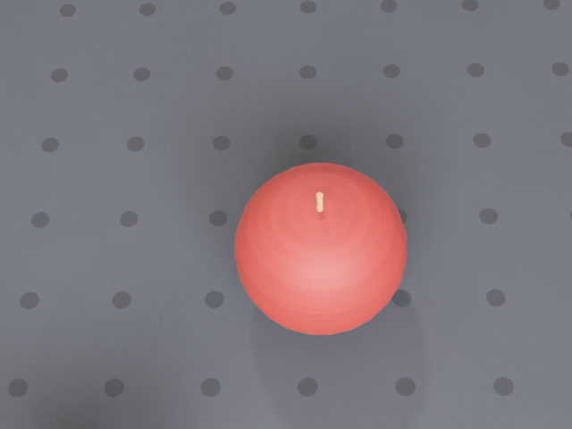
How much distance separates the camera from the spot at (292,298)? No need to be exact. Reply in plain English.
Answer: The camera sees the spot at (292,298) at a depth of 44 centimetres.
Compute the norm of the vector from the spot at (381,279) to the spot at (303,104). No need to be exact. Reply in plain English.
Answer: The vector from the spot at (381,279) to the spot at (303,104) has a length of 13 centimetres.
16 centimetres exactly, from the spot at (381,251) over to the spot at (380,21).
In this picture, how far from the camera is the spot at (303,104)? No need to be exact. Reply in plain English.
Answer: Relative to the camera, the spot at (303,104) sits at a depth of 53 centimetres.
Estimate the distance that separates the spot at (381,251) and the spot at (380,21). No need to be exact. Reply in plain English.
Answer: Taking depth into account, the spot at (381,251) and the spot at (380,21) are 16 centimetres apart.
